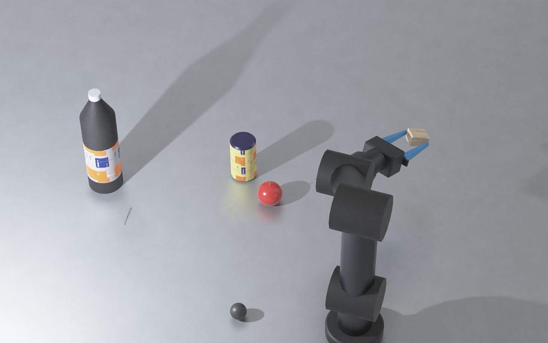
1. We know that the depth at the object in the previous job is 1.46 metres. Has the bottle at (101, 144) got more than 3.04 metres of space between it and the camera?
Yep.
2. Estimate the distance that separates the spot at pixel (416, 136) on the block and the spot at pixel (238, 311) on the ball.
0.63 metres.
